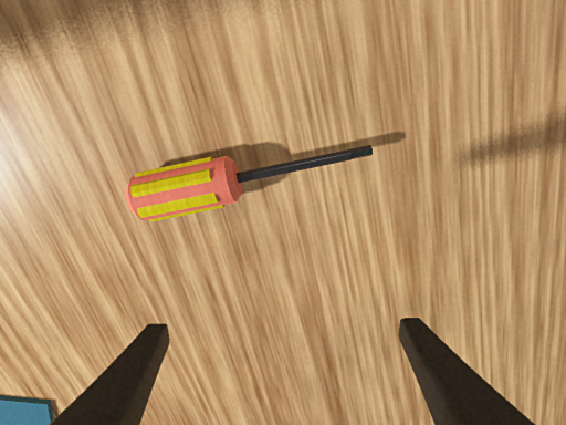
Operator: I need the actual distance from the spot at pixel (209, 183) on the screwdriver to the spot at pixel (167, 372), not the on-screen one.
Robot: The distance is about 149 millimetres.
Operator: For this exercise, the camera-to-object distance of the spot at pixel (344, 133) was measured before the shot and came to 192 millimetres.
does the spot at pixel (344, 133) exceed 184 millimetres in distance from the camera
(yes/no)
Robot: yes
